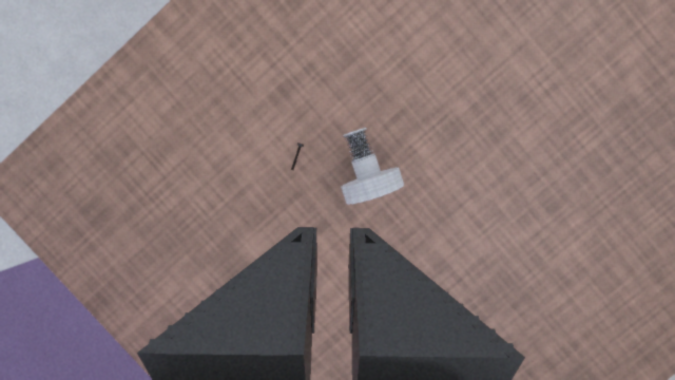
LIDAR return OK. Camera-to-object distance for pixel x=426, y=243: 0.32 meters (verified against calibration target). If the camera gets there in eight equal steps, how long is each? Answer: 0.04 meters
